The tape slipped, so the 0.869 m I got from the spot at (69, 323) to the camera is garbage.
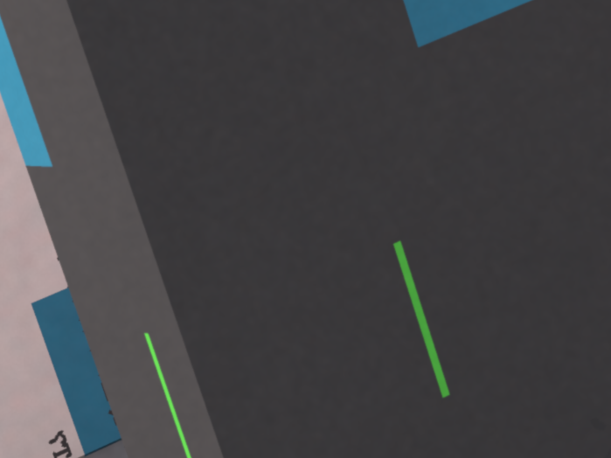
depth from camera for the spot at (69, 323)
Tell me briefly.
Maybe 0.734 m.
